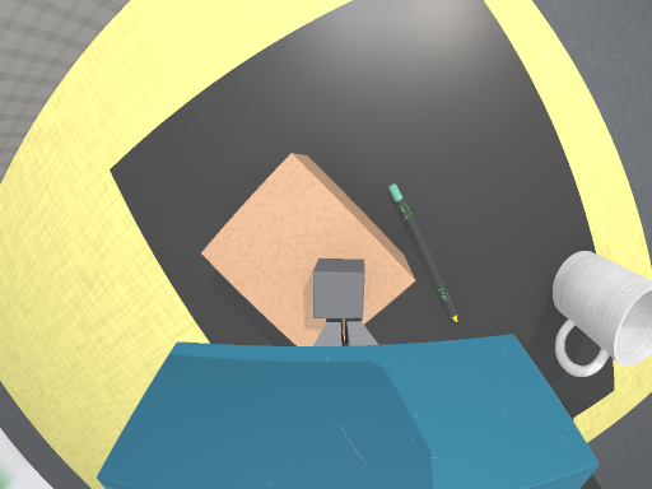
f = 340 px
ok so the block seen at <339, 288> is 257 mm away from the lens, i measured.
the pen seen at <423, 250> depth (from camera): 364 mm
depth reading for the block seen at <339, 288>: 257 mm
